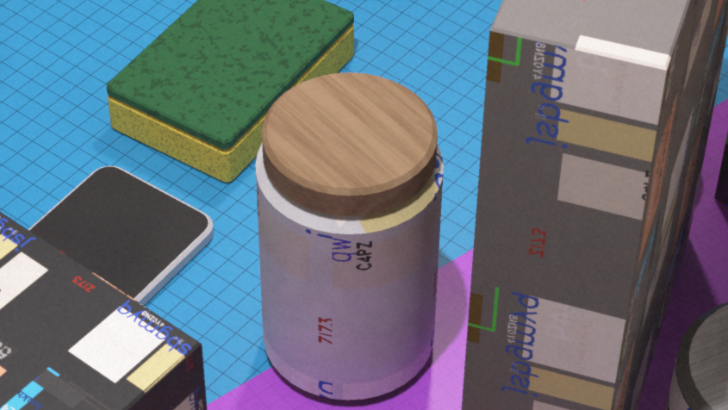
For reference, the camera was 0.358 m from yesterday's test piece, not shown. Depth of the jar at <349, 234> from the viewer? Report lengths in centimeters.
74.4

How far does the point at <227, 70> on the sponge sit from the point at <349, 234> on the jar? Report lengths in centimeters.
20.6

